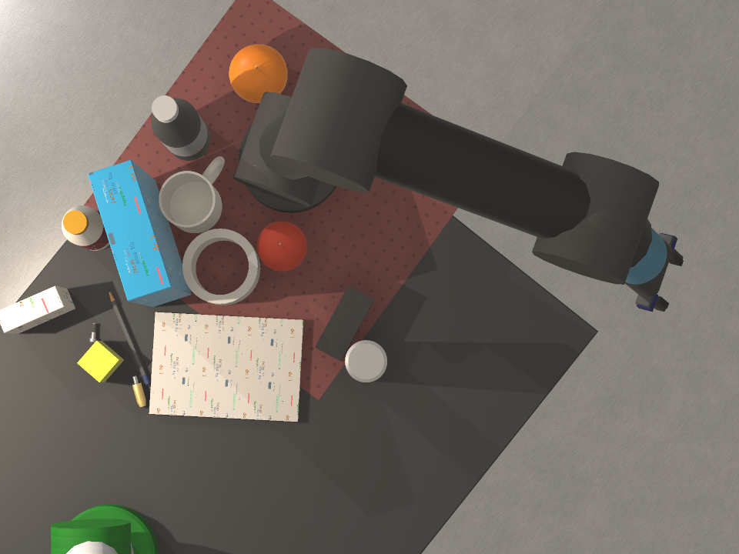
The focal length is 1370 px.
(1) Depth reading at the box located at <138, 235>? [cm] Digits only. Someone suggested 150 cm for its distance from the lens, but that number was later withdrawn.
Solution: 165
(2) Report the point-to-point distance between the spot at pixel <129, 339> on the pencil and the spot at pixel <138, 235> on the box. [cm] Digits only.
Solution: 23
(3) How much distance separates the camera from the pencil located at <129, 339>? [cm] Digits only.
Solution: 183
